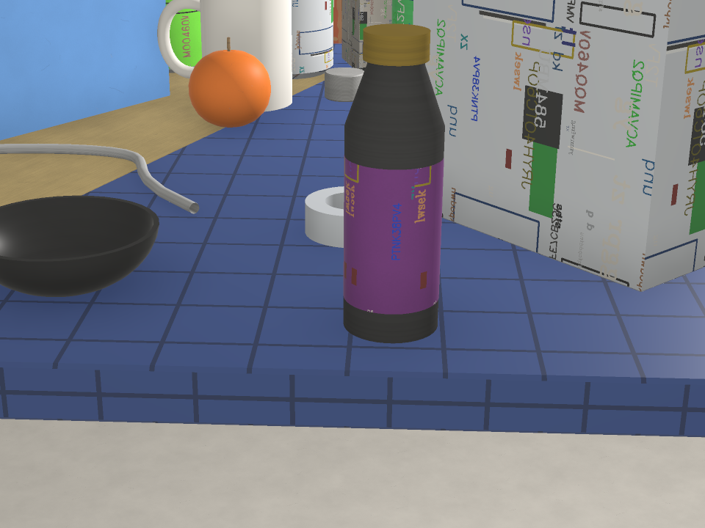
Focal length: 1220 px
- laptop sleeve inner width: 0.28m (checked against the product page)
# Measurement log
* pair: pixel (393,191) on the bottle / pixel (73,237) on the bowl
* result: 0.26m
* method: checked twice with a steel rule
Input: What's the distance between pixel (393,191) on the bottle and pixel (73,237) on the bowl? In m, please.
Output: 0.26 meters
